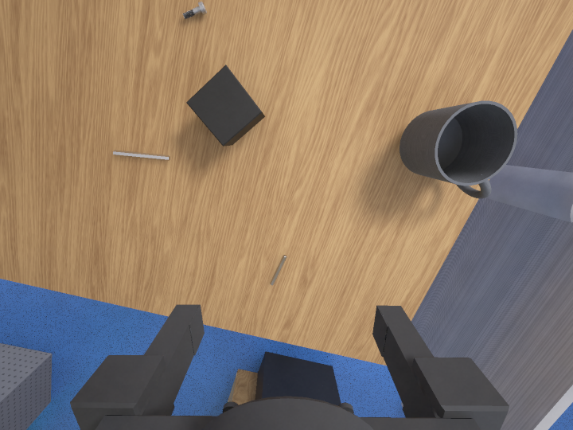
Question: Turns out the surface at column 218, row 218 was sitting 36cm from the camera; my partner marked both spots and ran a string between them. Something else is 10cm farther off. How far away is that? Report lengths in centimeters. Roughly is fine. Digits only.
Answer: 46

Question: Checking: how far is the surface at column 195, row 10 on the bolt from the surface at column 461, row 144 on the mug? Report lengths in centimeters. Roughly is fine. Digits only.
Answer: 37

